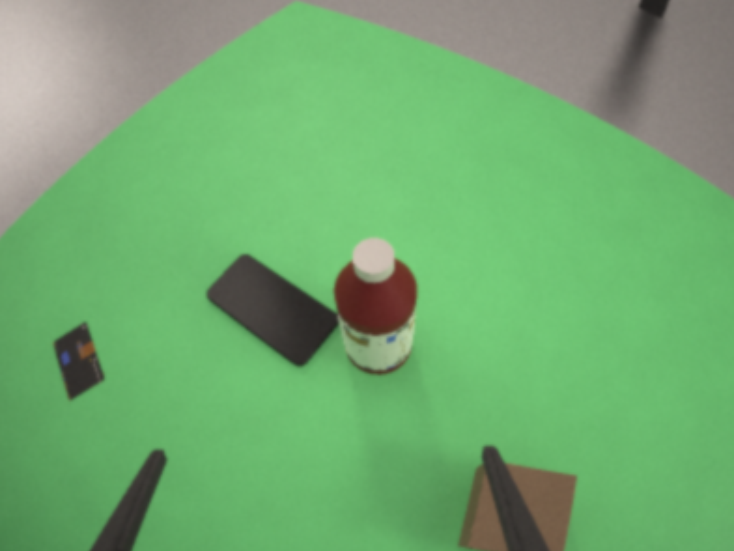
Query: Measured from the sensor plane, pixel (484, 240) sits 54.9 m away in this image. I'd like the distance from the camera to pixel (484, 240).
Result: That 54.9 m doesn't fit this picture. I'd estimate 54.9 centimetres.
